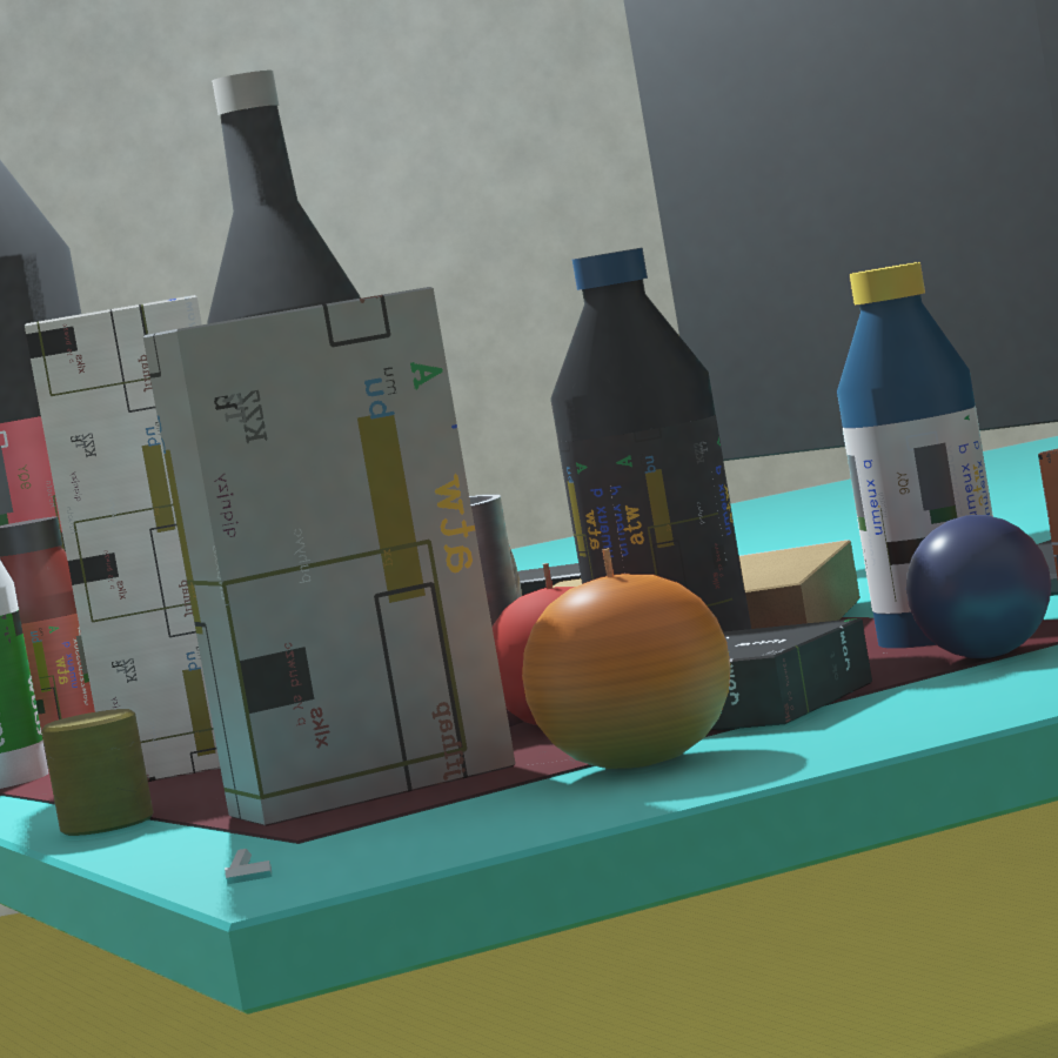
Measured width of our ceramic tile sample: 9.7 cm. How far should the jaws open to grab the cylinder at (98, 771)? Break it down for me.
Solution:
Depth: about 117.5 cm
Endpoints: (50, 781), (144, 764)
Span in pixels = sqrt((144 - 50)^2 + (781 - 764)^2) = 96 px
Focal length: about 3110 px
Physical span = depth * span in pixels / focal length = 117.5 * 96 / 3110 = 3.6 cm
